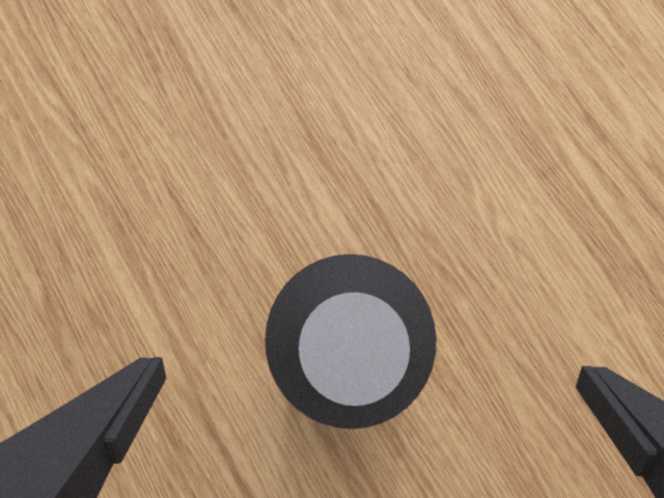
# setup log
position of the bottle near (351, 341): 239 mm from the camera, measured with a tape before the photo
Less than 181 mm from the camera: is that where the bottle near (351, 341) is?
no
